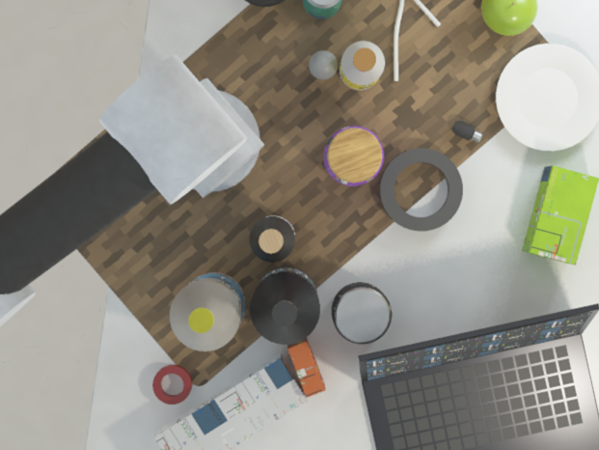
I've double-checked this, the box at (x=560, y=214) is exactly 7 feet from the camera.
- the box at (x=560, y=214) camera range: 7 feet
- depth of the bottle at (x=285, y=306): 6 feet
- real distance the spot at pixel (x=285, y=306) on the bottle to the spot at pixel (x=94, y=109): 4 feet
